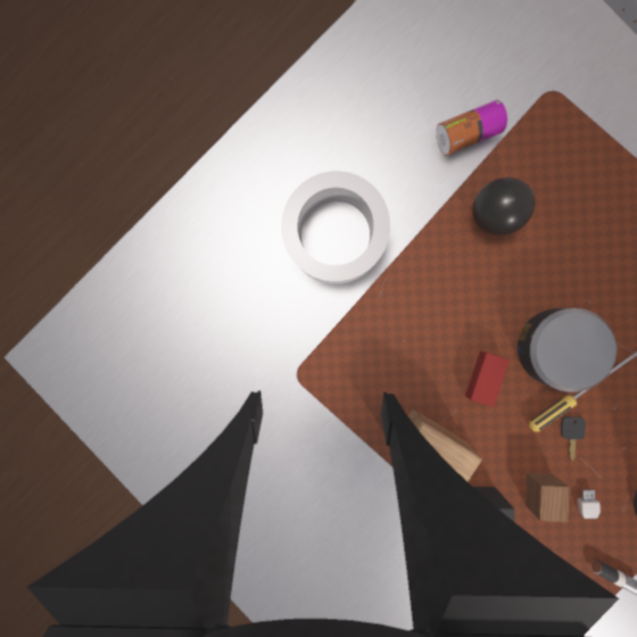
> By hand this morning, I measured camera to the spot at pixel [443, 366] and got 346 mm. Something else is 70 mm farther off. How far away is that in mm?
416 mm
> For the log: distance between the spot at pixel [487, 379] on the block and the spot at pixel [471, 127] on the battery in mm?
222 mm
